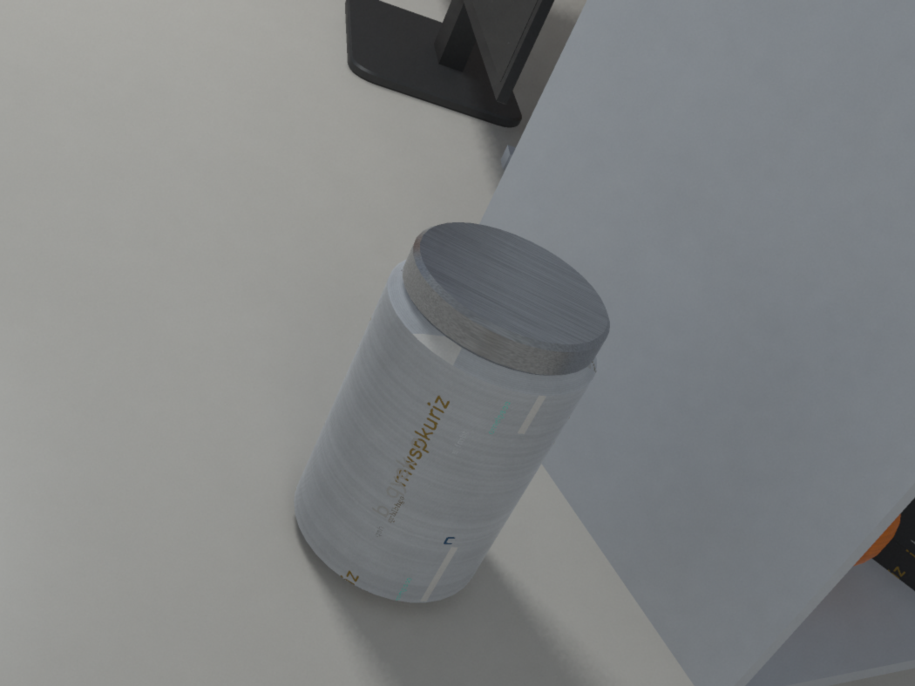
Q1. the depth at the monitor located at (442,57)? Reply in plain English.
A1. Around 101.1 centimetres.

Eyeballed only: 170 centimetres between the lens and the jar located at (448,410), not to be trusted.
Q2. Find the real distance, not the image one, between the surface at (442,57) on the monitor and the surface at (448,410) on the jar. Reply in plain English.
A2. 68.9 centimetres

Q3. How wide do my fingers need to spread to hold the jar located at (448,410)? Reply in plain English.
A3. 8.5 centimetres wide.

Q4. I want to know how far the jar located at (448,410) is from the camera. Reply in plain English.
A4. Around 39.2 centimetres.

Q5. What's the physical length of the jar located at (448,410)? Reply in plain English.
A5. 16 centimetres or so.

